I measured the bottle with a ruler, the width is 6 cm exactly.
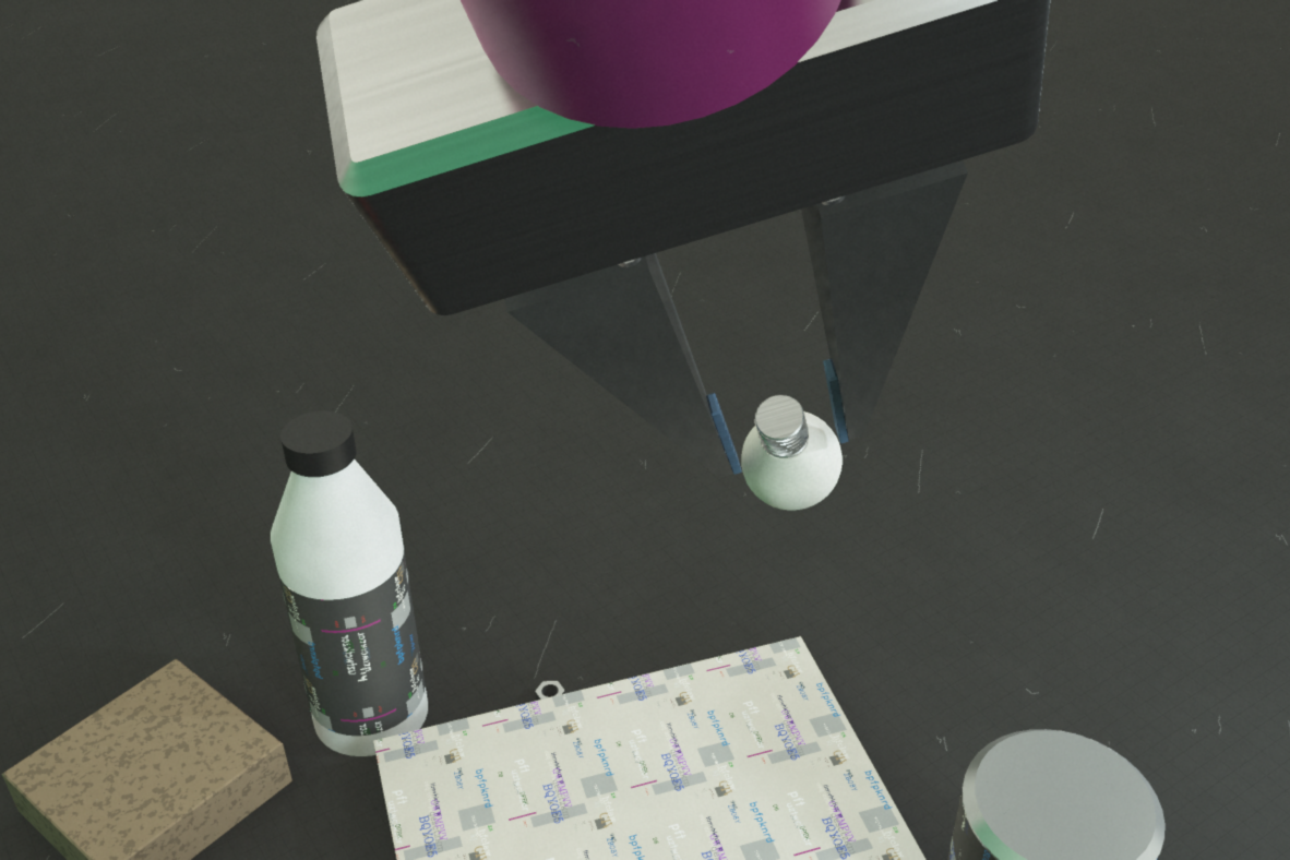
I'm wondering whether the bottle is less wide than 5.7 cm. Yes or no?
No.
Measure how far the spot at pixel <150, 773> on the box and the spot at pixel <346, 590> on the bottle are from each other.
Approx. 14.2 cm.
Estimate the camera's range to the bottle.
Approx. 65.8 cm.
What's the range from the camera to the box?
Approx. 68.2 cm.
